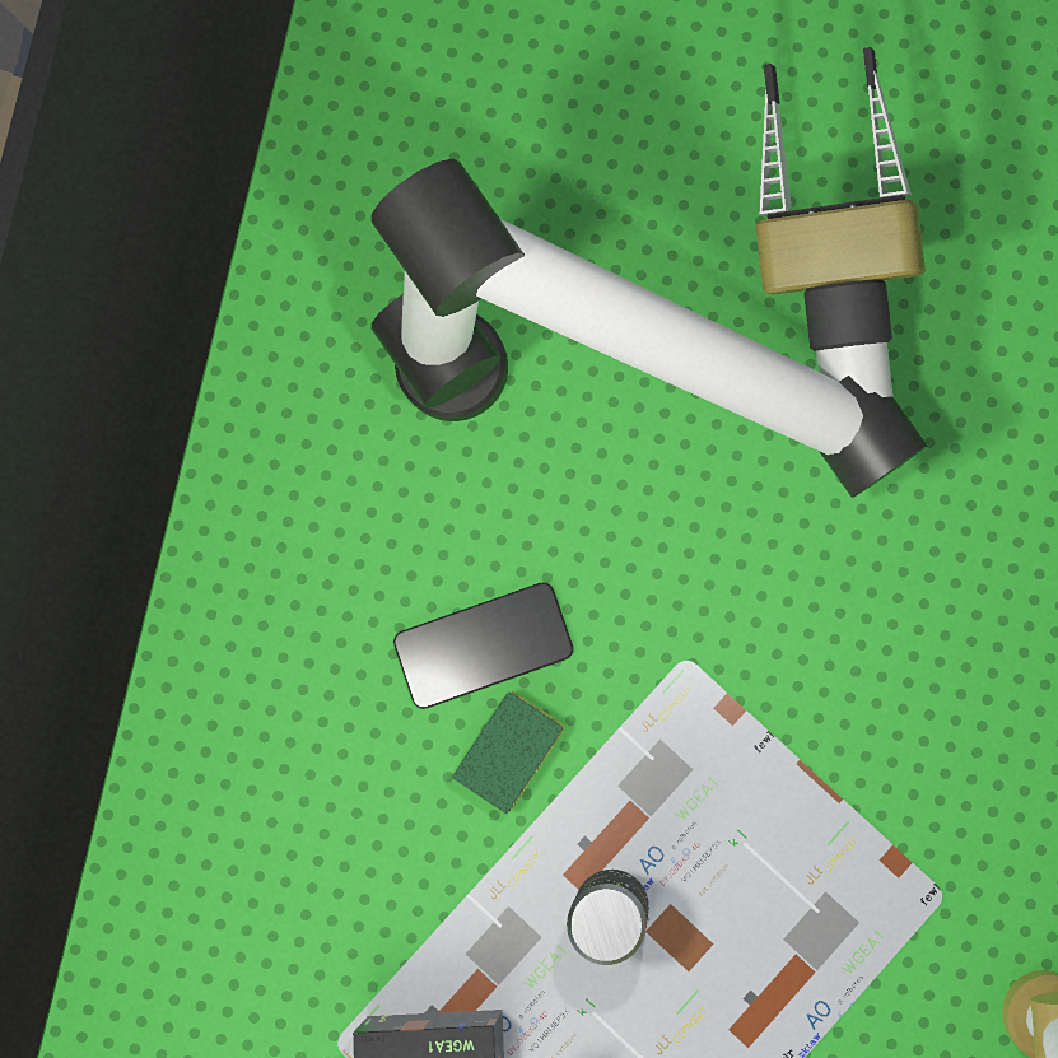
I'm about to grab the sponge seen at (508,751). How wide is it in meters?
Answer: ~0.06 m.
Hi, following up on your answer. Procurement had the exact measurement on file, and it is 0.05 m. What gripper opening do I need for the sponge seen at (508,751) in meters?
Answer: 0.05 m.
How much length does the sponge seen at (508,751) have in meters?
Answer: ~0.08 m.
